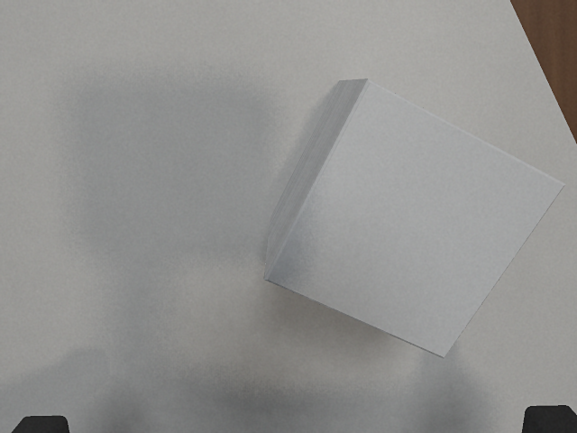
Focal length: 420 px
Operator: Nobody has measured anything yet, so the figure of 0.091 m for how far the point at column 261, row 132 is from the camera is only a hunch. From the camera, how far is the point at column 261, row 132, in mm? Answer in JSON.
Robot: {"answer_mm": 120}
